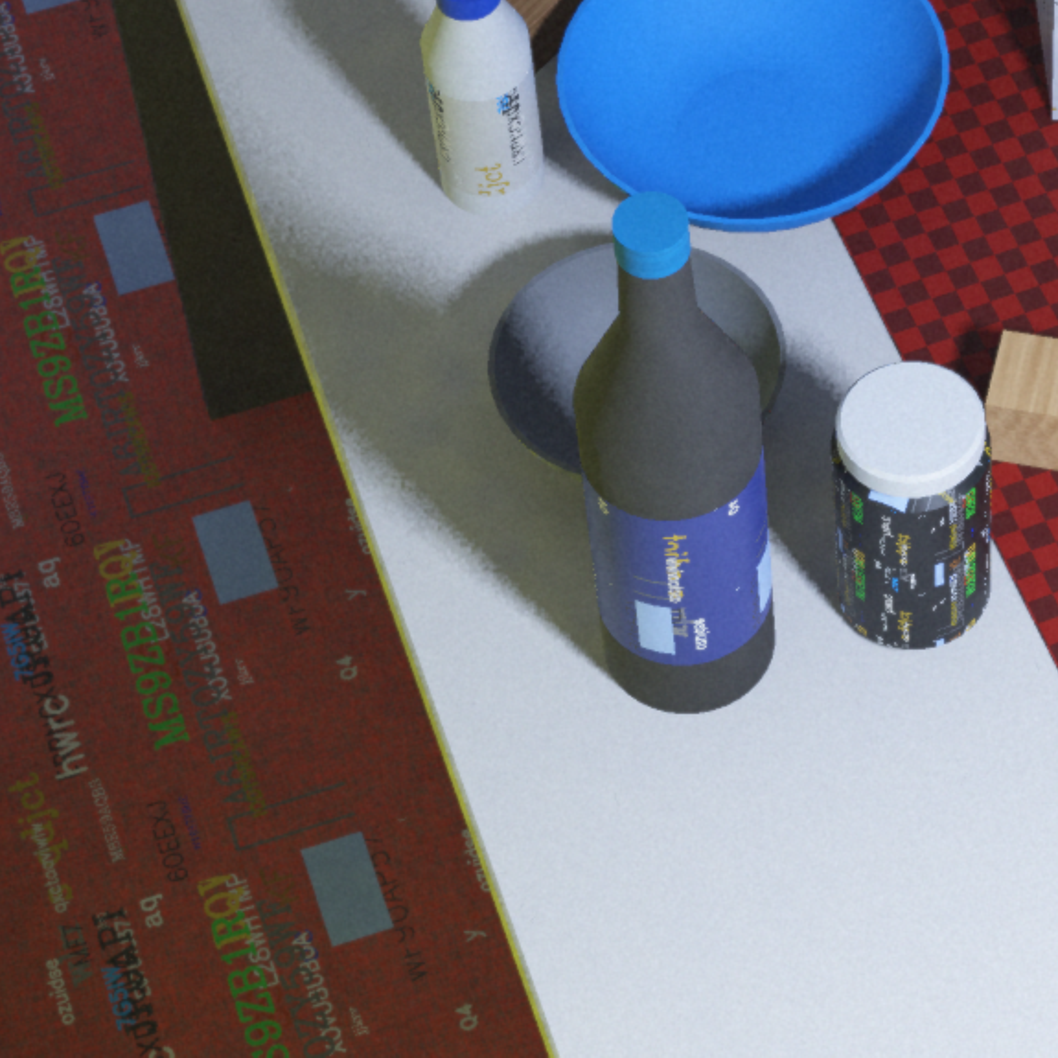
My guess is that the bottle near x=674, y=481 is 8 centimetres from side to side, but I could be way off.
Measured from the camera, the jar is 195 centimetres away.
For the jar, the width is 7 centimetres.
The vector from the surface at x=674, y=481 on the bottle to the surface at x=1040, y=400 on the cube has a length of 24 centimetres.
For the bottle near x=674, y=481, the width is 7 centimetres.
